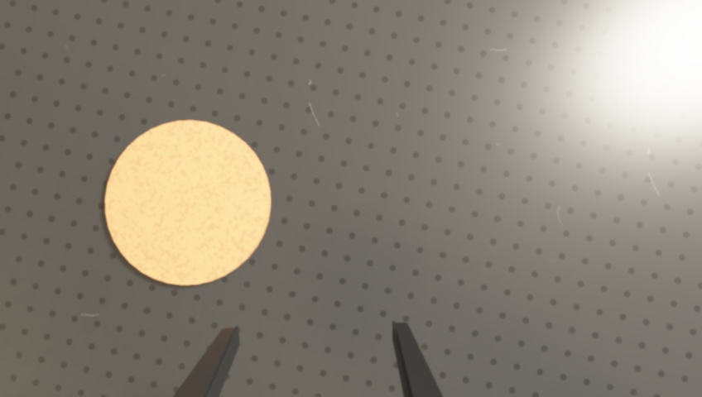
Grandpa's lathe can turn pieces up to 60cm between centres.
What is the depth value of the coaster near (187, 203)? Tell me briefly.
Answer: Depth: 23.1cm.
